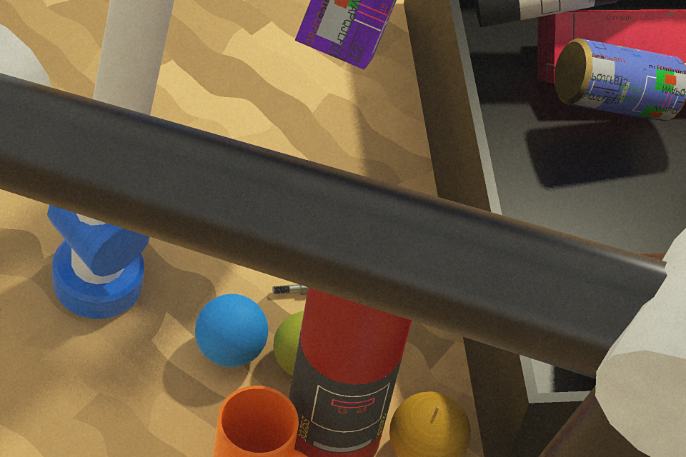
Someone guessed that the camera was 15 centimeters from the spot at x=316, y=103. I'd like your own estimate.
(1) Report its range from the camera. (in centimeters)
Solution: 190.4
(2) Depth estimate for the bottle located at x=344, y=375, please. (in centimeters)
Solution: 151.8
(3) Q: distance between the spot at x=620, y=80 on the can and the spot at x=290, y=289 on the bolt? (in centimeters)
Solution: 38.4
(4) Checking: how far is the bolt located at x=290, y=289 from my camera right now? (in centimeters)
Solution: 175.3
